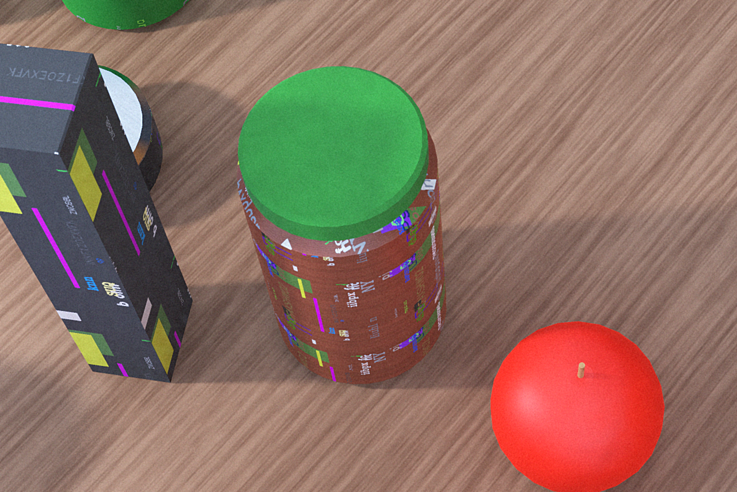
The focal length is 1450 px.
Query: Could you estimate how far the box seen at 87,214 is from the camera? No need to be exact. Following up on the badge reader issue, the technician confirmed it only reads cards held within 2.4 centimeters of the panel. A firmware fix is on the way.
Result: The camera is 55 centimeters from the box seen at 87,214.
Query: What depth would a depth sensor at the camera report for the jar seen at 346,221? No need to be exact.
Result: 55 centimeters or so.
